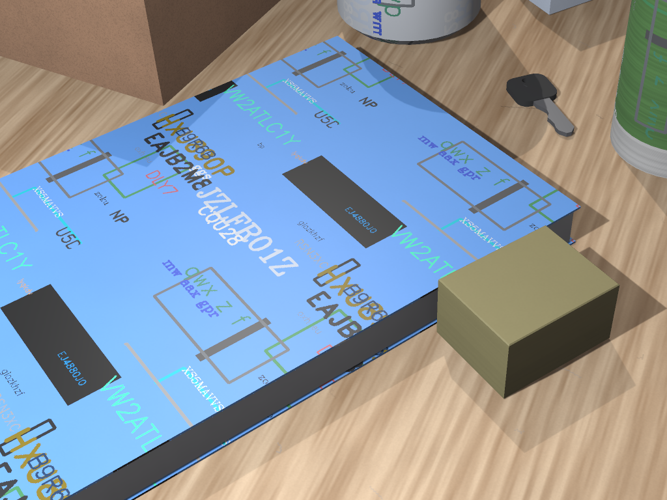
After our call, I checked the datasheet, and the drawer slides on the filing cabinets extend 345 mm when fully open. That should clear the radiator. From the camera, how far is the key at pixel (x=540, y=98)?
514 mm.

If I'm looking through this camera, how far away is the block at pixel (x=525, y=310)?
377 mm.

